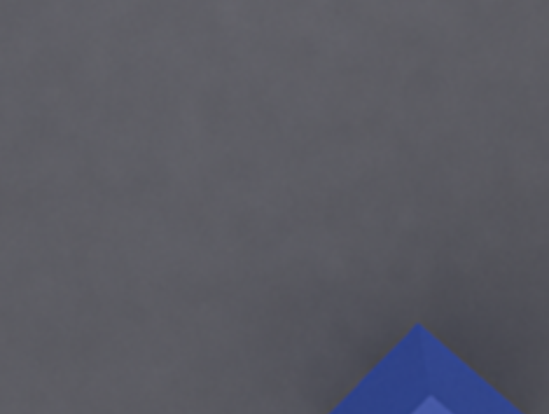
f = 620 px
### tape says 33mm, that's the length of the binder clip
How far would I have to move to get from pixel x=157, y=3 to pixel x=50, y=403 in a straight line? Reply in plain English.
71mm

